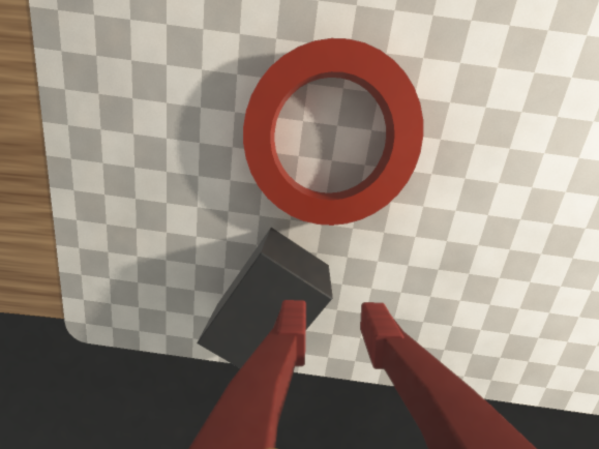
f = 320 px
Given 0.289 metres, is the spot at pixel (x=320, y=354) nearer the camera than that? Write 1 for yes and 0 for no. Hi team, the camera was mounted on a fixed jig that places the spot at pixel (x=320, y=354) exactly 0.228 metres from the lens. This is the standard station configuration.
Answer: 1.
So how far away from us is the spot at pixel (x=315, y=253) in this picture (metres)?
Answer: 0.206 metres from the camera.
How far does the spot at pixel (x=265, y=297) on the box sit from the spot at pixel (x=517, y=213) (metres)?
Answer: It comes to 0.156 metres.
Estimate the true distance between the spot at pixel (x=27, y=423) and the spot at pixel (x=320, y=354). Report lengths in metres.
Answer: Straight line: 1.205 metres.
